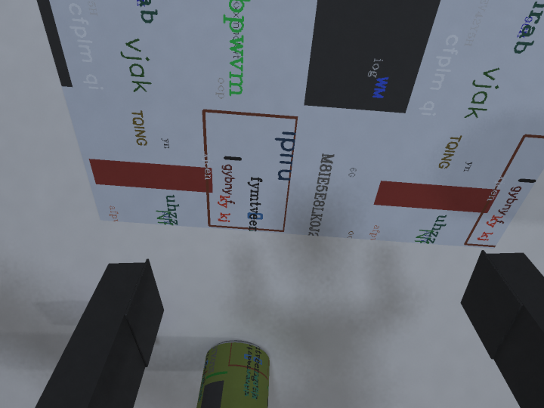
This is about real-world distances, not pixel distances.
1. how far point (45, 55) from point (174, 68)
My estimate is 7 cm.
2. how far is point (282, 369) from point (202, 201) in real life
Looks like 23.7 cm.
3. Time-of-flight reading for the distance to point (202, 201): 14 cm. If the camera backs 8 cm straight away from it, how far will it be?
It works out to 22 cm.
